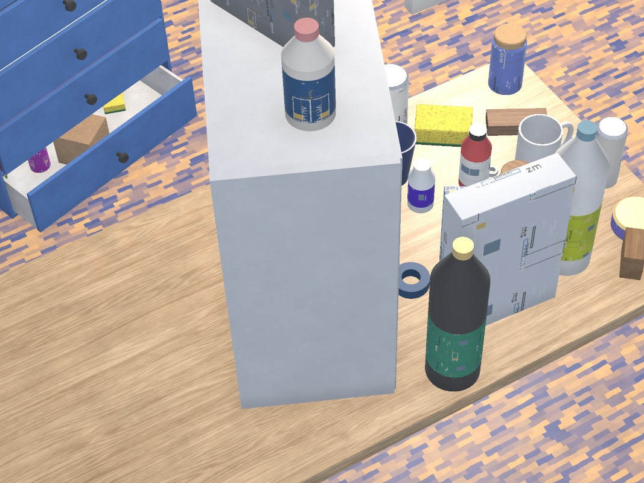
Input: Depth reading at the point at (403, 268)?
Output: The point at (403, 268) sits about 7.3 ft away.
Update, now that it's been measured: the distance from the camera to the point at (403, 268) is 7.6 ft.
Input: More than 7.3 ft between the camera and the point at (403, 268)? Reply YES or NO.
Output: YES
